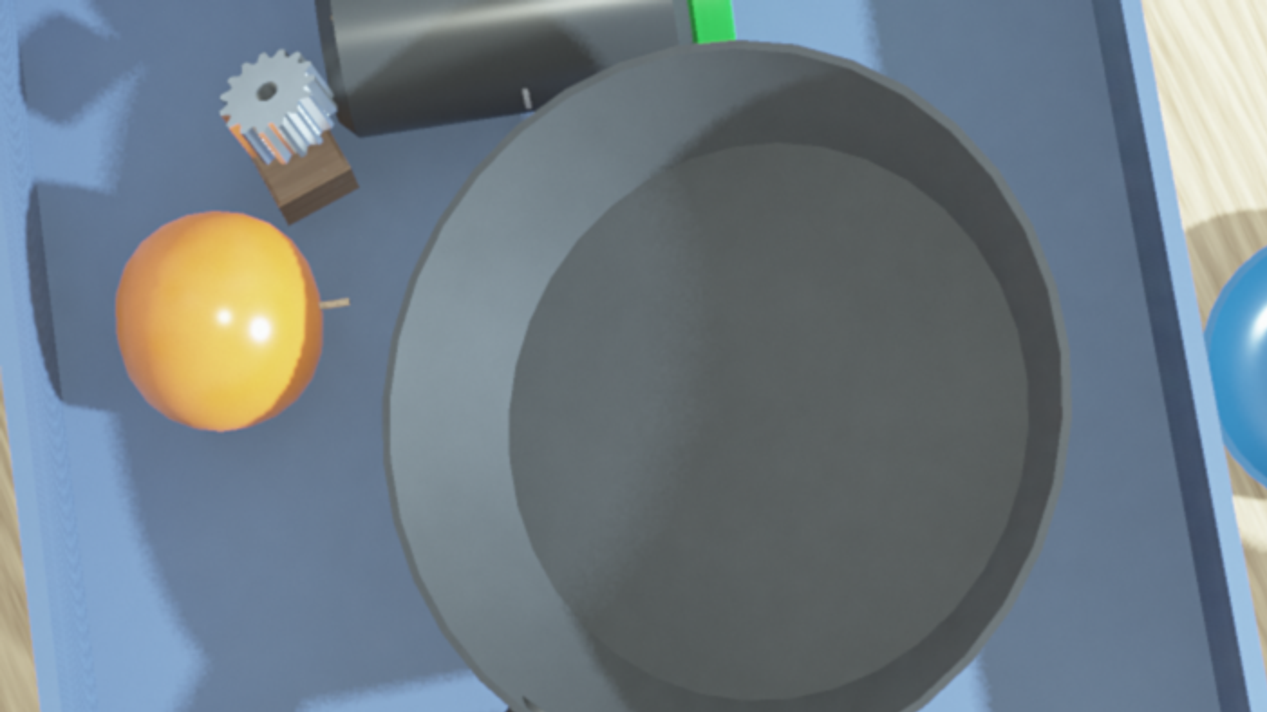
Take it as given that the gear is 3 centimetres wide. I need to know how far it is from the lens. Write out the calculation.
Actual size ≈ 3.0 cm, as given
Endpoints: (238, 137), (319, 76)
Size in pixels = √((319 - 238)² + (137 - 76)²) = 101 px
Focal length ≈ 3570 px
Distance from the camera = focal length · actual size / size in pixels = 3570 · 3.0 / 101 = 106.0 cm
